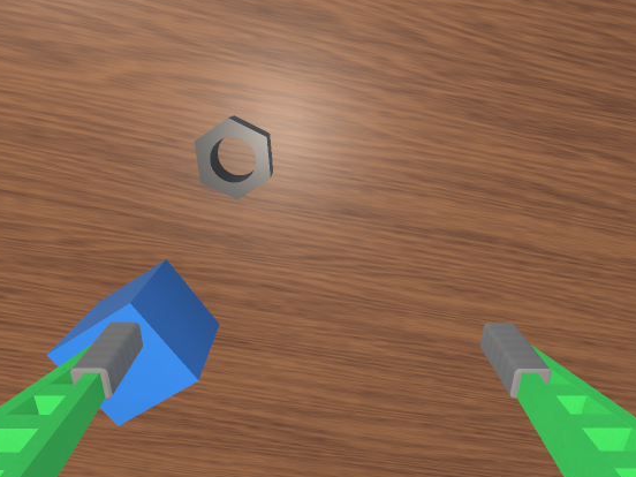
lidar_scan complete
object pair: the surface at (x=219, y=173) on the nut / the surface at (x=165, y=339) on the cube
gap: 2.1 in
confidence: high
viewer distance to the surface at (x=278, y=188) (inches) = 5.5
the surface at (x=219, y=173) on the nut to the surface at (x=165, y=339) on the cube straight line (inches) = 2.1
